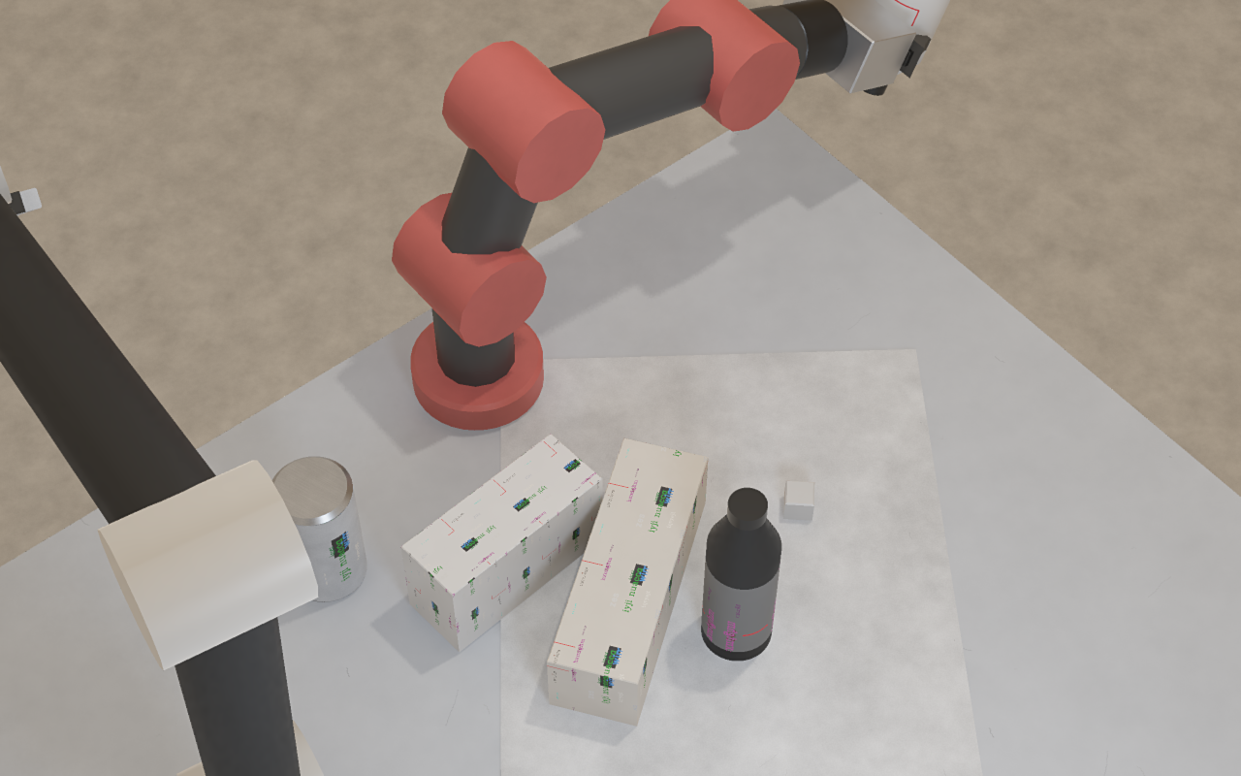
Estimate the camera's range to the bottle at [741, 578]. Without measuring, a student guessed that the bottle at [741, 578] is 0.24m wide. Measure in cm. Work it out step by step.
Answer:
Actual size ~ 5.5 cm
Edges: (705, 571), (777, 577)
Size in the image = sqrt((777 - 705)**2 + (577 - 571)**2) = 72 px
Focal length ~ 2040 px
Depth = focal length * actual size / size in the image = 2040 * 5.5 / 72 = 155.8 cm
